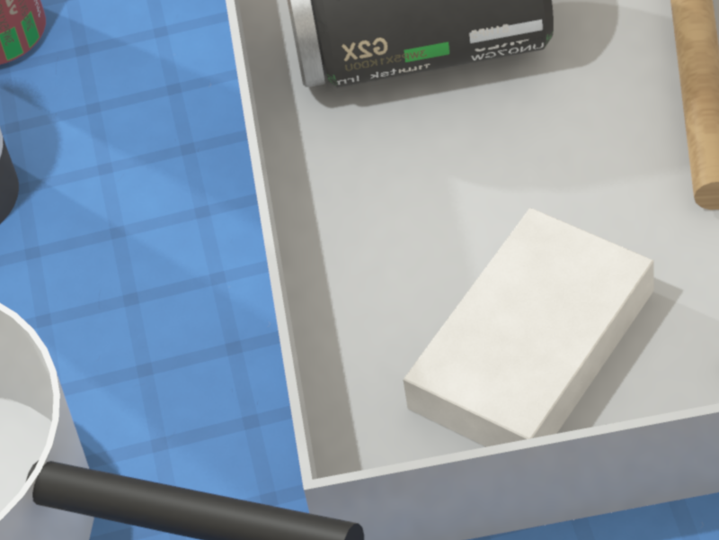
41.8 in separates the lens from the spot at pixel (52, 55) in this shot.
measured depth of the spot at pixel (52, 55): 41.8 in.
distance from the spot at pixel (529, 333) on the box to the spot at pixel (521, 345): 0.3 in.
